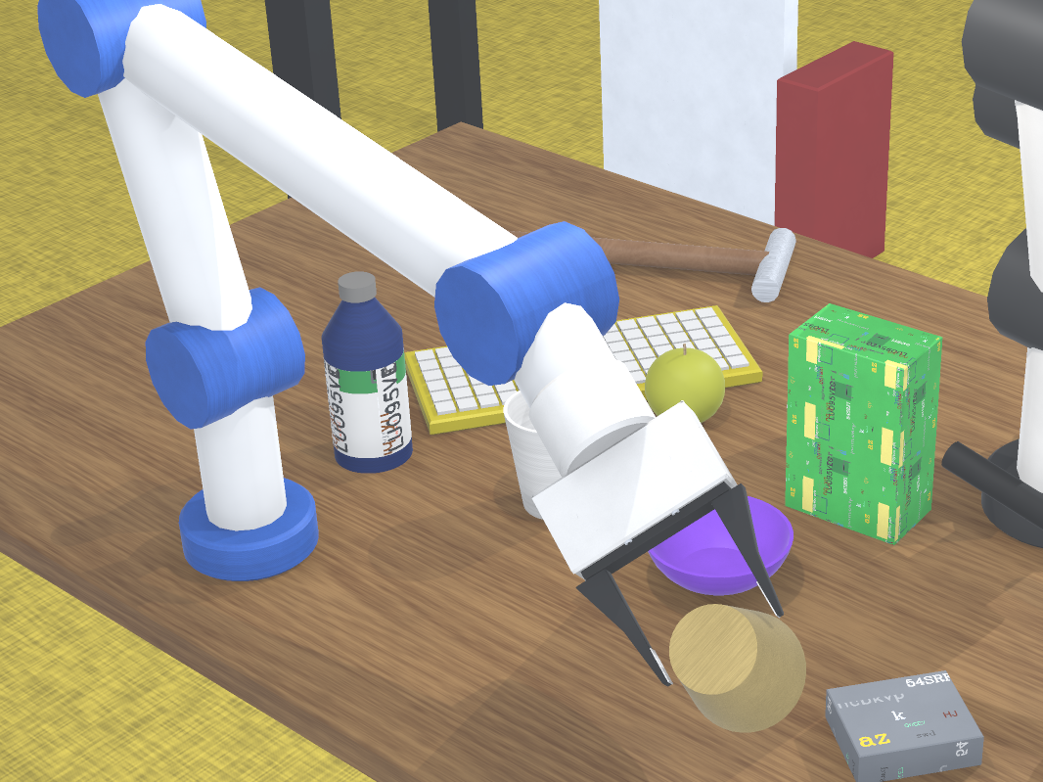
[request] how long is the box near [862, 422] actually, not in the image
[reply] 172 mm.
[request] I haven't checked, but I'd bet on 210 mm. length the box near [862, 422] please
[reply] 172 mm.
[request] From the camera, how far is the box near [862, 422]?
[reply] 1547 mm.
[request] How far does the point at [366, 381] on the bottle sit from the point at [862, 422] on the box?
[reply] 406 mm.
